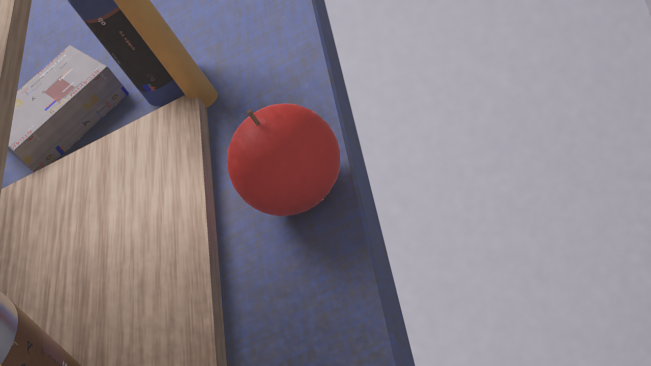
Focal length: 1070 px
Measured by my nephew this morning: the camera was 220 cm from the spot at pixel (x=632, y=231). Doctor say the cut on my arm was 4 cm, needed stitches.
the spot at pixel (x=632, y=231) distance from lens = 220 cm
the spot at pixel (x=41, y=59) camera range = 120 cm
